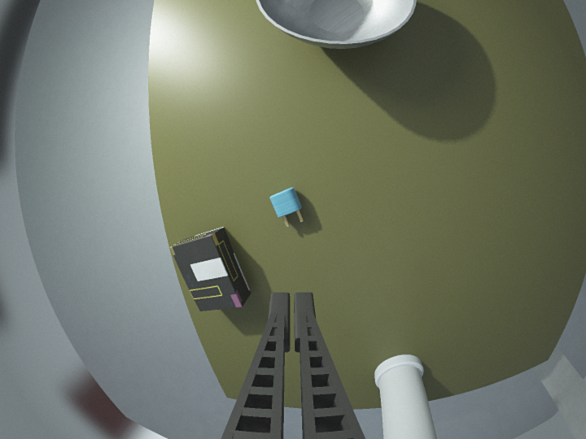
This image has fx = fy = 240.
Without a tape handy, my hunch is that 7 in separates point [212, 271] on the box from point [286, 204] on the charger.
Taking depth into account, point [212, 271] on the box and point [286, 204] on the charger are 5 in apart.
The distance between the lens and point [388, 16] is 8 in.
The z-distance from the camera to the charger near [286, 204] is 11 in.
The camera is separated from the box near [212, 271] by 12 in.
